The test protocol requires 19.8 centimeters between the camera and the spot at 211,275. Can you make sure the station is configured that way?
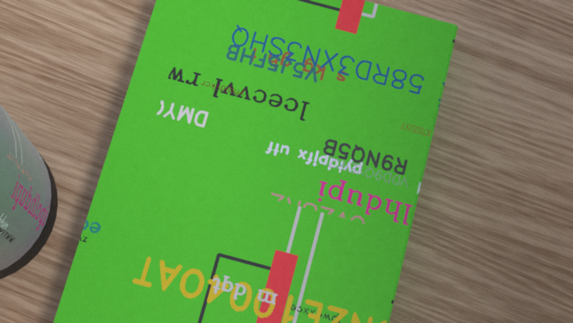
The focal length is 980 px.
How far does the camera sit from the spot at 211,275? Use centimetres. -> 37.8 centimeters
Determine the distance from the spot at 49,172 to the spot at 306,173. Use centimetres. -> 10.4 centimeters
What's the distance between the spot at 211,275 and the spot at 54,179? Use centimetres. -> 8 centimeters
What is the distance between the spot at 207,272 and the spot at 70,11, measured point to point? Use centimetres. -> 13.2 centimeters
